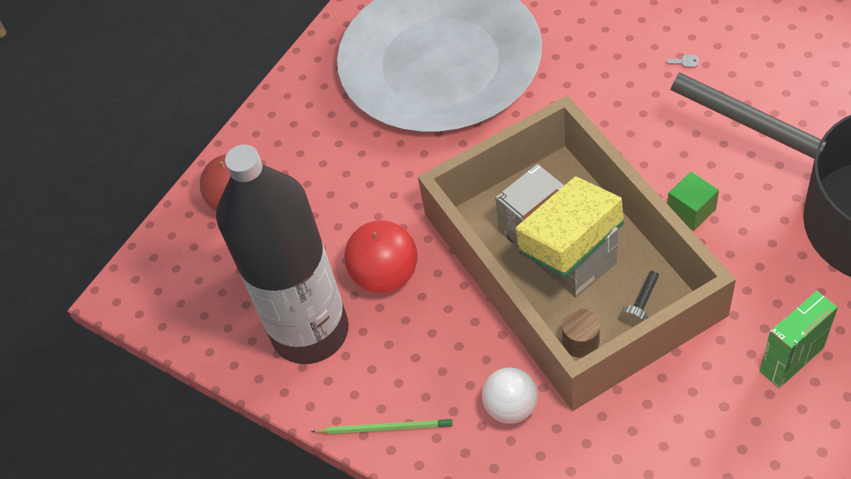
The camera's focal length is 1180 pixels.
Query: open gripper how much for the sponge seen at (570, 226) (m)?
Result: 0.07 meters
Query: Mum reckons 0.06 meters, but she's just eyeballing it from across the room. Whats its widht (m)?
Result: 0.07 meters
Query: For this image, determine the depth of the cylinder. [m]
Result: 1.22 meters
